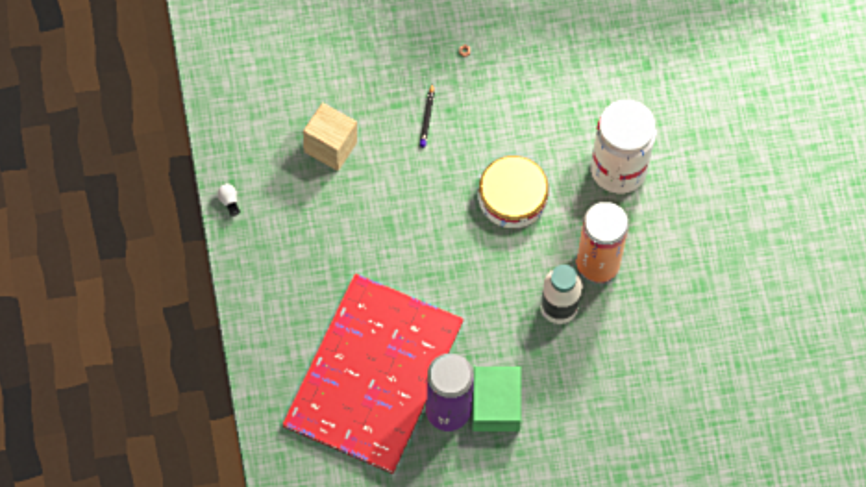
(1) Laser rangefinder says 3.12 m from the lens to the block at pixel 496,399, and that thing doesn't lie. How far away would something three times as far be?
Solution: 9.36 m
